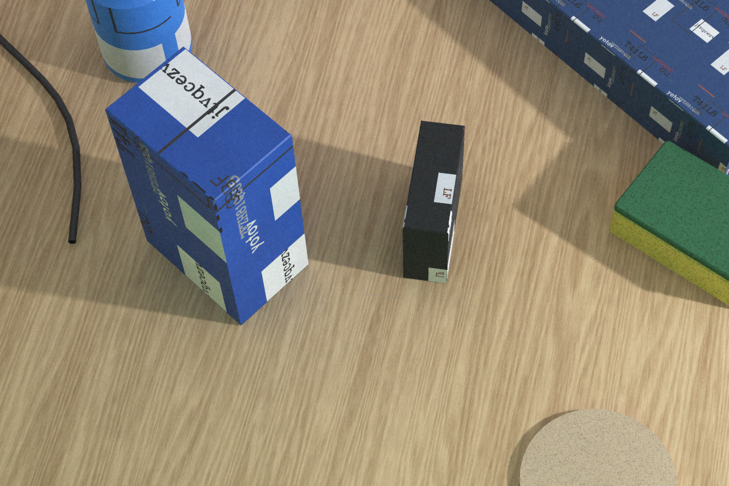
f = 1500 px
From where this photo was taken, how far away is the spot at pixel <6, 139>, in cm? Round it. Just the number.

106

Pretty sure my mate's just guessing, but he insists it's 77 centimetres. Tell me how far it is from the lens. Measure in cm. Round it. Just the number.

106

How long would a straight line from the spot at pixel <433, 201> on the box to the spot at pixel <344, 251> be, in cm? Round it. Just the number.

9

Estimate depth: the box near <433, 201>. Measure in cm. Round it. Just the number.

95

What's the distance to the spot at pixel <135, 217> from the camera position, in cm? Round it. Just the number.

102

